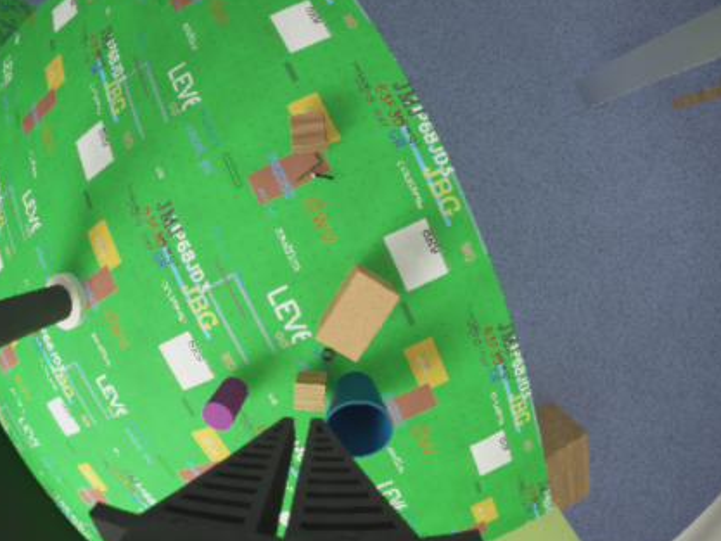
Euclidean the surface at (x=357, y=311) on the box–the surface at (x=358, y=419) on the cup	168 mm.
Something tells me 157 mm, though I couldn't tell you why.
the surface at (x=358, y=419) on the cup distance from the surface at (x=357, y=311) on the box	168 mm.
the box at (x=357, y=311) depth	347 mm.
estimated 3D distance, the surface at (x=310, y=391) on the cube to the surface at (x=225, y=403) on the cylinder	107 mm.
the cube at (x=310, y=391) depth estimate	405 mm.
